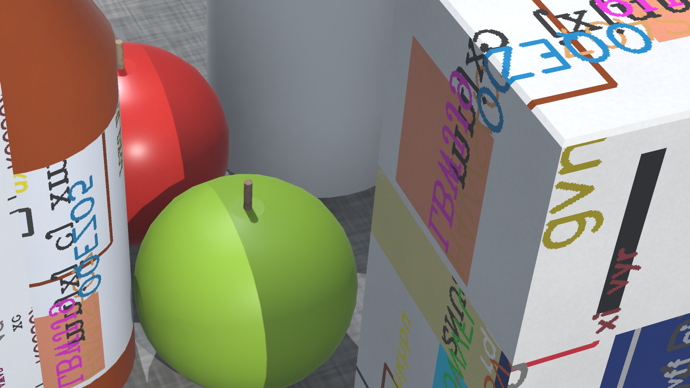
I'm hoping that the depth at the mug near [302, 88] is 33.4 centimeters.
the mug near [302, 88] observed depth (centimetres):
45
